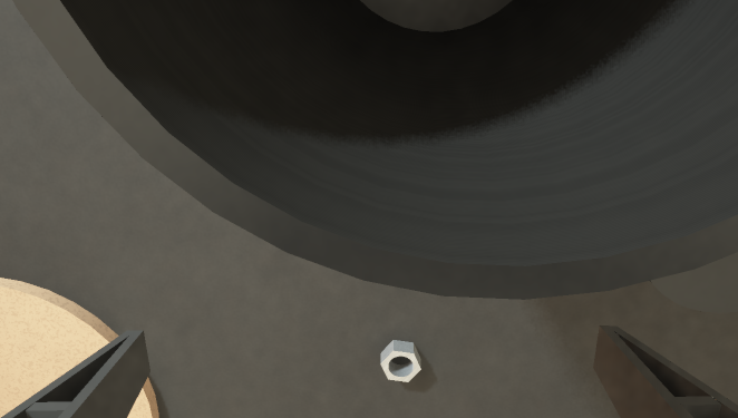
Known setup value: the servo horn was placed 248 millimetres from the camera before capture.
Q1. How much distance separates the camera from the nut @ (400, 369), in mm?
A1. I'd say 151 millimetres.

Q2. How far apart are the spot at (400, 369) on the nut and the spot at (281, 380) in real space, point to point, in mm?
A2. About 35 millimetres.

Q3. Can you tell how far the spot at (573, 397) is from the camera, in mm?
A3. Maybe 154 millimetres.

